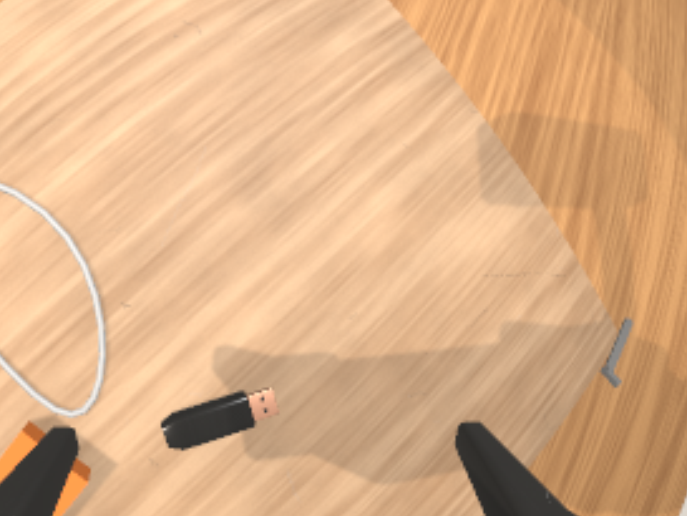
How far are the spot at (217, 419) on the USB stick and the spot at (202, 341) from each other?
3.5 cm
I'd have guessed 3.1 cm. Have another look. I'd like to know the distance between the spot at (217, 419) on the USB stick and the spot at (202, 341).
3.5 cm
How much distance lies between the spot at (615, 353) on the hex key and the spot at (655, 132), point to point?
17.7 cm
